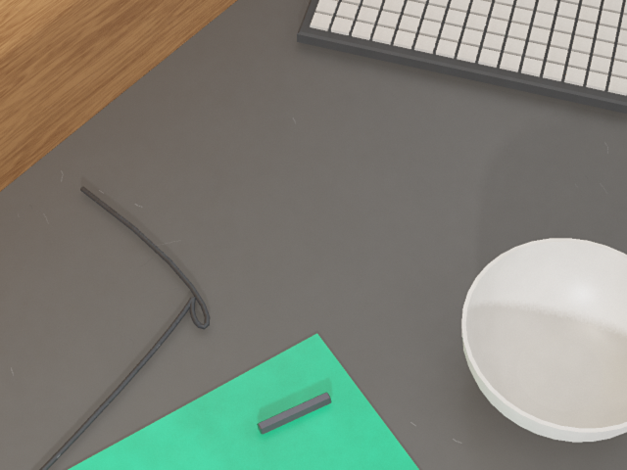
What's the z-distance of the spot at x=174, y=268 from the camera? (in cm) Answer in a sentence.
The spot at x=174, y=268 sits about 108.2cm away.
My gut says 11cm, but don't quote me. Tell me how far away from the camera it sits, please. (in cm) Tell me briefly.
Maybe 108.2cm.
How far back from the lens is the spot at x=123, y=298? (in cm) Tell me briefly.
Roughly 107.2cm.
